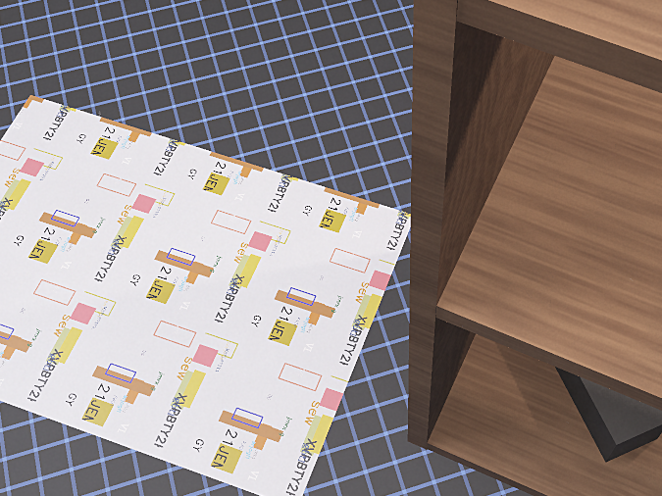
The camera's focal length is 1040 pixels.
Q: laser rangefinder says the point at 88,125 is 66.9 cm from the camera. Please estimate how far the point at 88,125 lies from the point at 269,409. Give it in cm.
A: approx. 22.4 cm
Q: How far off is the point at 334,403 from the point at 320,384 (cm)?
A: approx. 1.4 cm
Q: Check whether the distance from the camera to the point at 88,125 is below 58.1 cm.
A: nope
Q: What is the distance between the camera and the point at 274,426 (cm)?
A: approx. 57.2 cm
